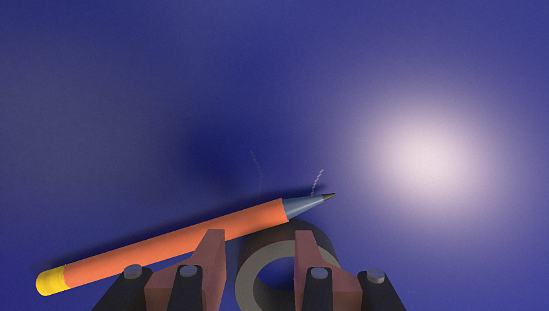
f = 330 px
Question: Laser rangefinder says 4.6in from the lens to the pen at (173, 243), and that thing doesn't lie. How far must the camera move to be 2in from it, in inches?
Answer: 2.6in

